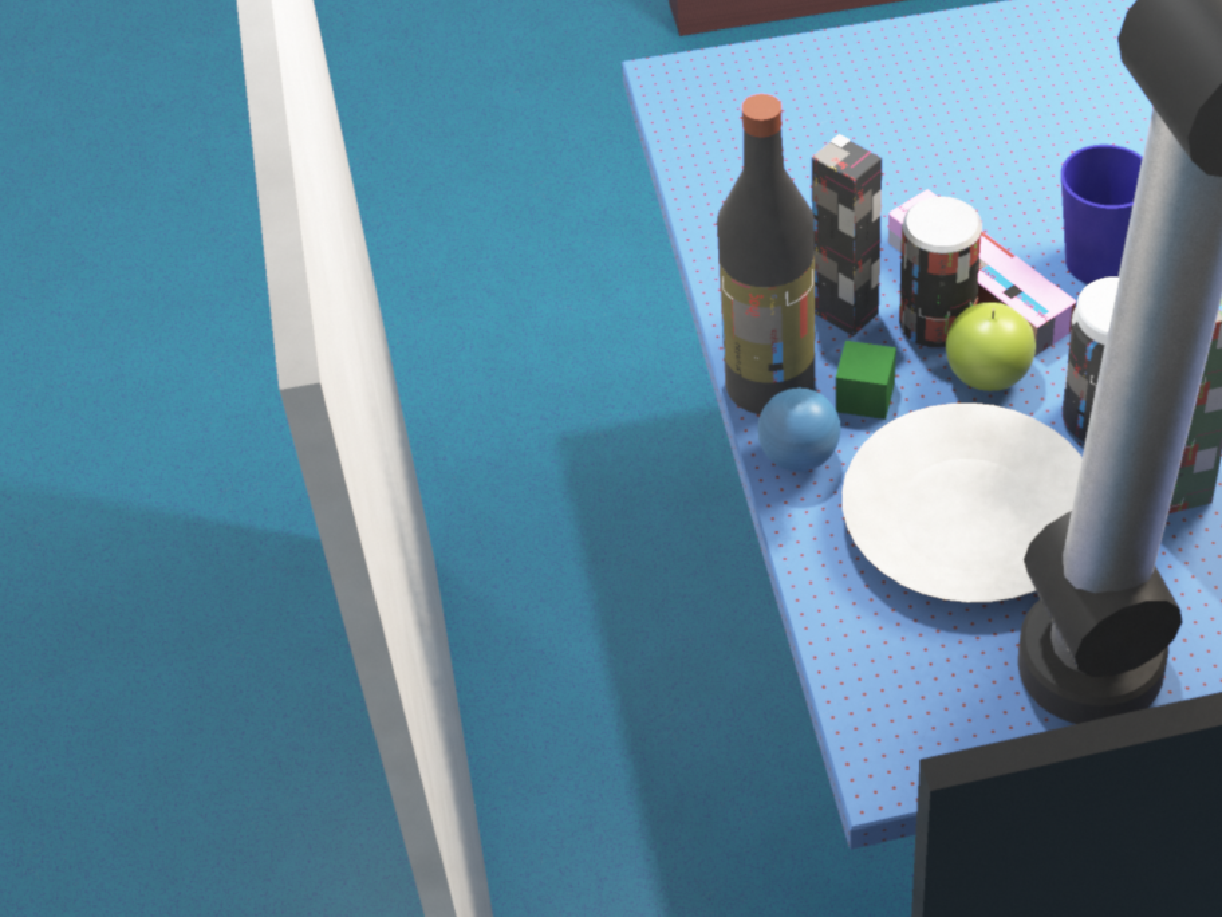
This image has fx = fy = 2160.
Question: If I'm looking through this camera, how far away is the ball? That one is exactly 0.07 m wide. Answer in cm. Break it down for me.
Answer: Actual span ≈ 7.0 cm (given)
Opposite edges: (759, 430), (839, 430)
Apparent span = 839 - 759 = 80 px
Distance from the camera = focal length × actual span / apparent span = 2160 × 7.0 / 80 = 189.0 cm
